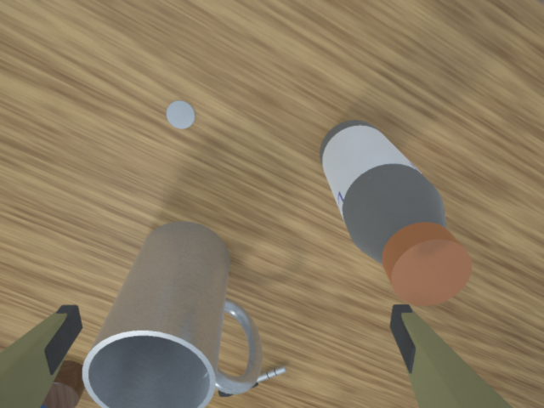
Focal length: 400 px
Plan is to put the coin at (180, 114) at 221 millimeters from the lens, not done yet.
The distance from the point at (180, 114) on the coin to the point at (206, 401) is 173 millimeters.
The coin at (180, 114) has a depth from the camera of 264 millimeters.
